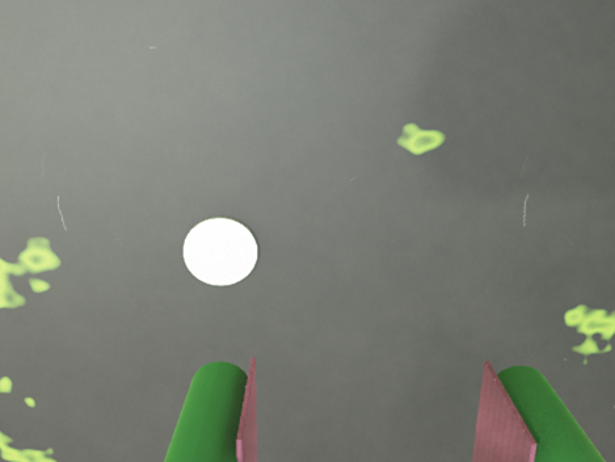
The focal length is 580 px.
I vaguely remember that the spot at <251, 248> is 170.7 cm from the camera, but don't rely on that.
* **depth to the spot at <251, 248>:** 20.1 cm
